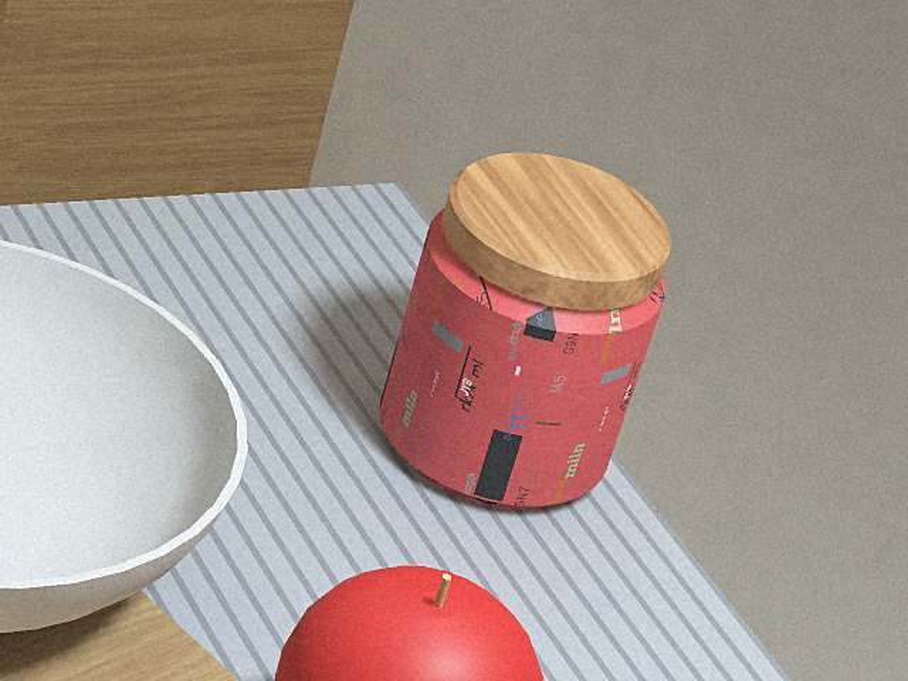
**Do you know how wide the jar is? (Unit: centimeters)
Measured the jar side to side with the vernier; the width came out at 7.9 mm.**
Roughly 7.9 cm. The 7.9 mm figure must have the wrong number or unit.

